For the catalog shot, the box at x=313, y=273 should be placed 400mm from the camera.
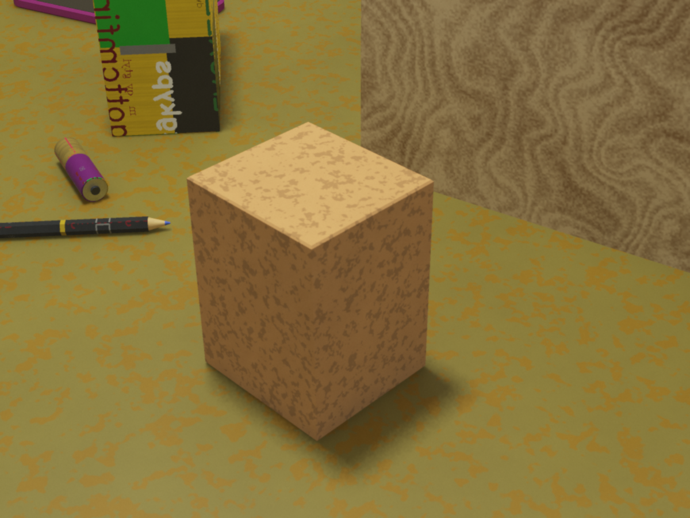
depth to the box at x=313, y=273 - 378mm.
